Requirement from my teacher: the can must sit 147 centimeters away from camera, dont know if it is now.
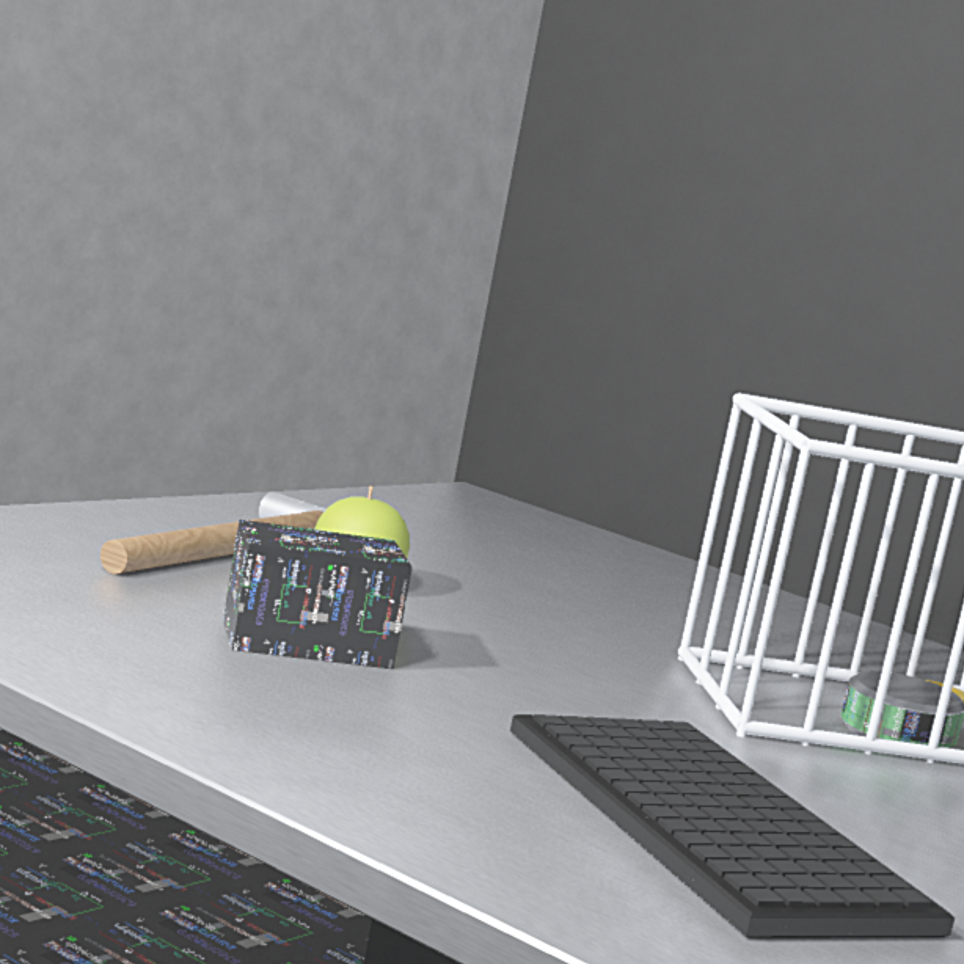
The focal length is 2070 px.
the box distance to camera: 138 centimeters
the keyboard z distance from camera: 116 centimeters
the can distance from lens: 144 centimeters
